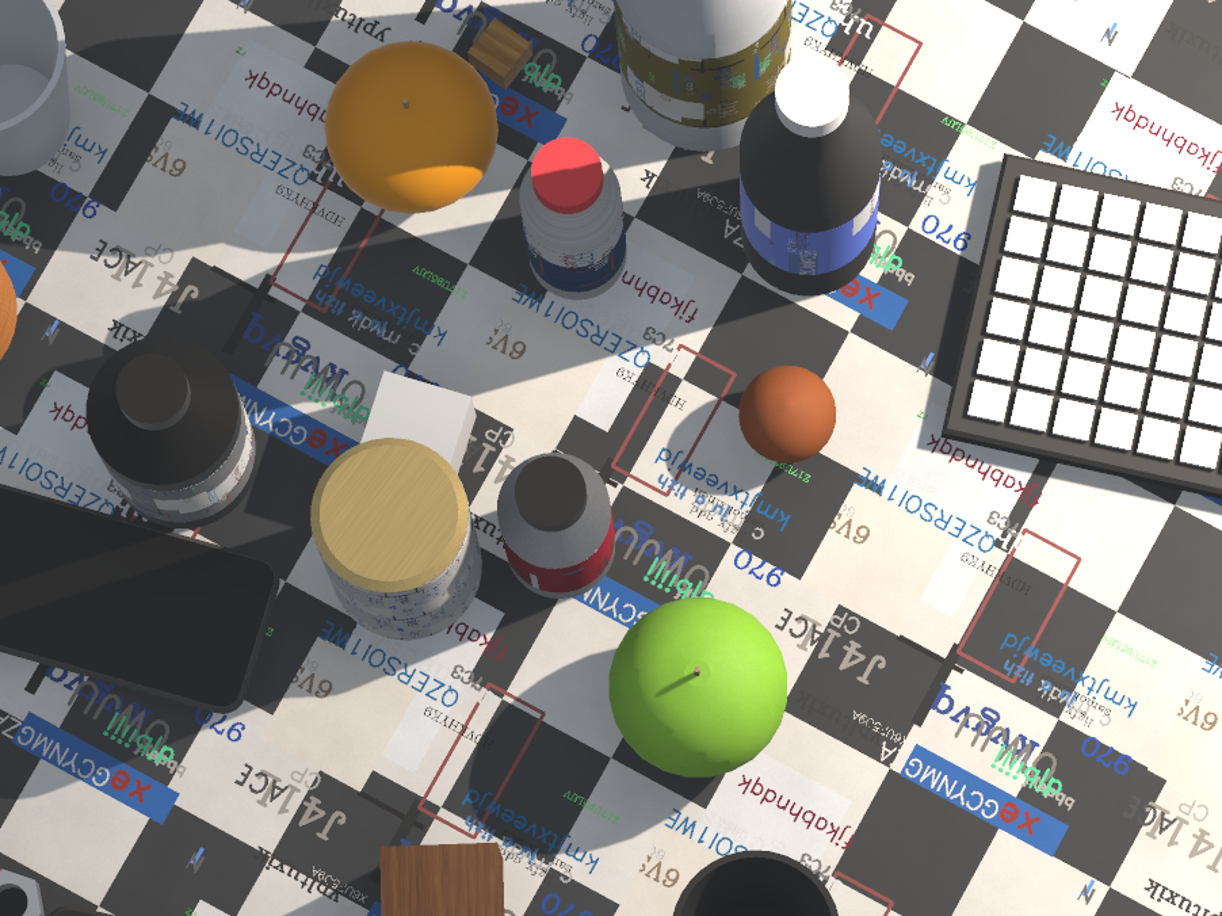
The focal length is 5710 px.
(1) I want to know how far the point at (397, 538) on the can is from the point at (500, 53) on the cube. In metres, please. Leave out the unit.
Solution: 0.26
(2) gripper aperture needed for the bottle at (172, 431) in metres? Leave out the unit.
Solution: 0.06
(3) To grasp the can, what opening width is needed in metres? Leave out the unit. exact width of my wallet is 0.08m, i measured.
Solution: 0.06
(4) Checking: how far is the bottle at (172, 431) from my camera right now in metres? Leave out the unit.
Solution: 2.39
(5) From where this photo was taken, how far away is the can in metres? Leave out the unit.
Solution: 2.38
